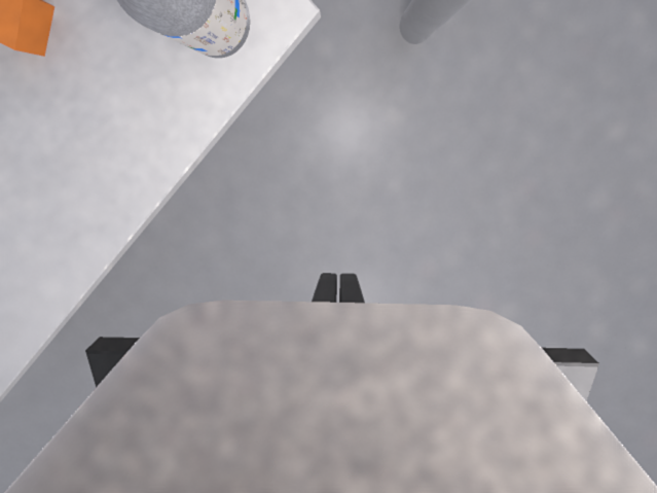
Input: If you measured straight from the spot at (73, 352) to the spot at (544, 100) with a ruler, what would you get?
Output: 177.1 cm
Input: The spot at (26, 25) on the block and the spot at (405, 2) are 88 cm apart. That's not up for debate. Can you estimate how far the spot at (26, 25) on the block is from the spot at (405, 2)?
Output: 88 cm
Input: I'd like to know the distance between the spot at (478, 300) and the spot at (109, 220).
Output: 112.5 cm
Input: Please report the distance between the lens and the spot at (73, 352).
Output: 132.3 cm
